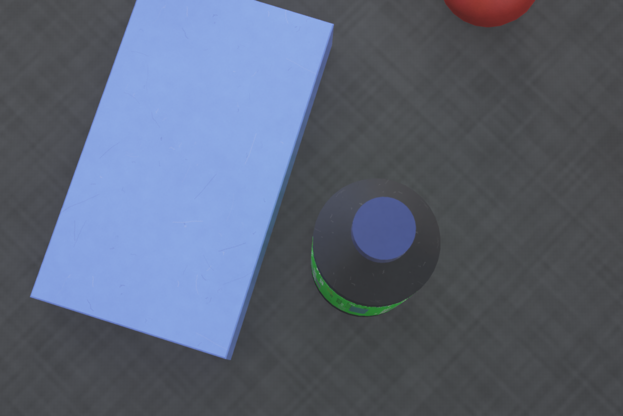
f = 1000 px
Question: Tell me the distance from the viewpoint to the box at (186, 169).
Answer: ~23.2 in

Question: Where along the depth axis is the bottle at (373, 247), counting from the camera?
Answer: ~18.5 in

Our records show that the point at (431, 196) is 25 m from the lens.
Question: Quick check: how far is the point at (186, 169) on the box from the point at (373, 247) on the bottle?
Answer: ~6.4 in

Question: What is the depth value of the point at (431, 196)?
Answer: 25 m can't be right. It looks like about 24.8 in.

